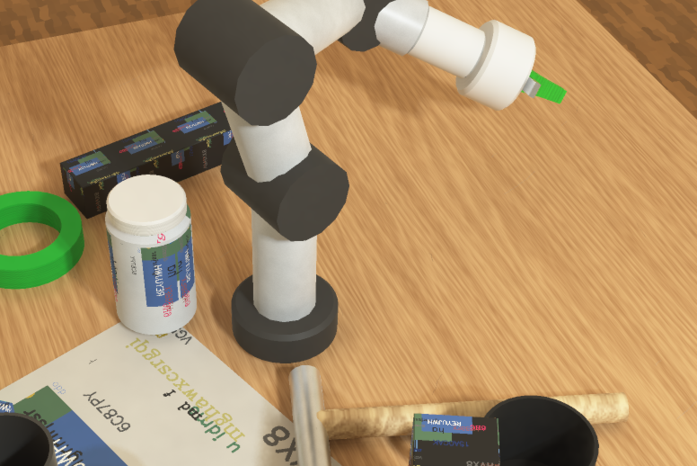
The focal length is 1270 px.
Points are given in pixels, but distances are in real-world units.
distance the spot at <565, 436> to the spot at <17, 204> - 567 mm
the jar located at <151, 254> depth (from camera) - 1050 mm
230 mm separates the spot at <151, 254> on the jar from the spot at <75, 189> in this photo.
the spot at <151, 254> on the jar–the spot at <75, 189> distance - 230 mm
